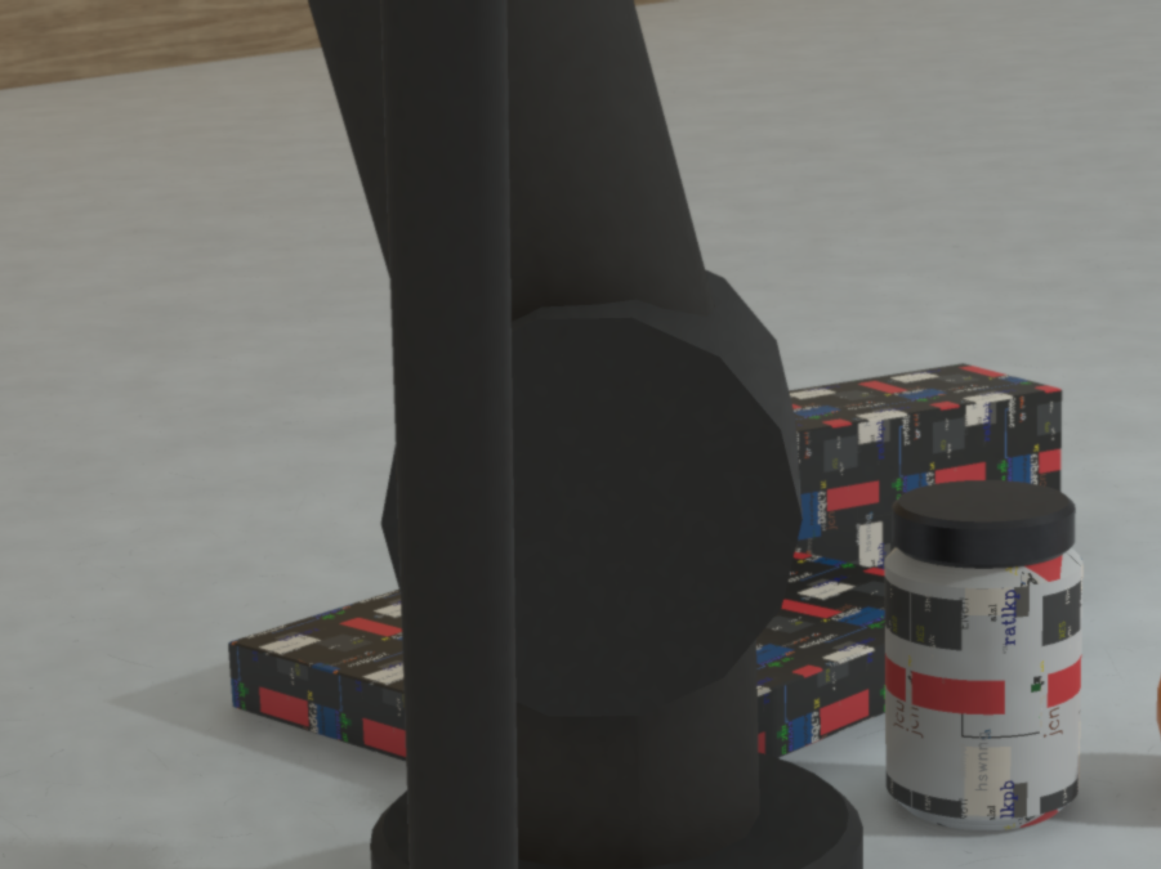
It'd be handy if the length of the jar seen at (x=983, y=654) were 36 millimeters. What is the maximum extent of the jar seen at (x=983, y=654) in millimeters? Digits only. 112
